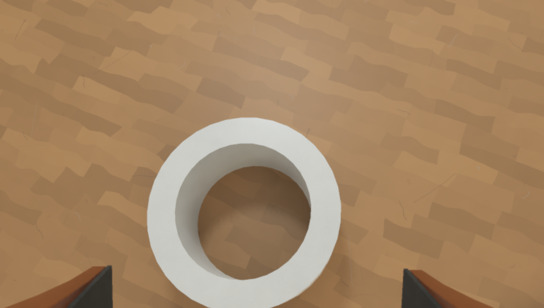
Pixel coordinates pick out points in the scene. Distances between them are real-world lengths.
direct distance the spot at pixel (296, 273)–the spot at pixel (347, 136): 4 inches
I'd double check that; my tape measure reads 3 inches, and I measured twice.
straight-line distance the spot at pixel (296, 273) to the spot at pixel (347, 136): 3 inches
